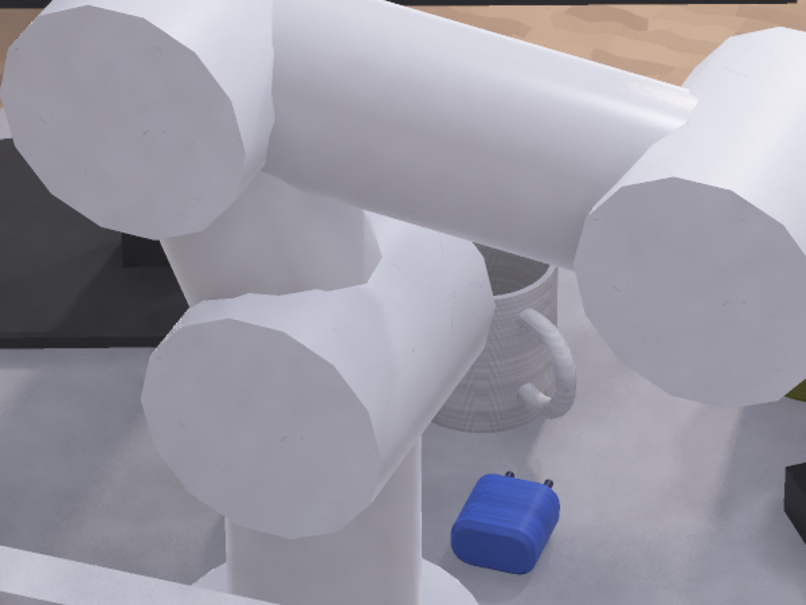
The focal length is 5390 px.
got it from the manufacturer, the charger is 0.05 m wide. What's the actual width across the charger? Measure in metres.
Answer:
0.05 m
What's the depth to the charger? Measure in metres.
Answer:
2.9 m
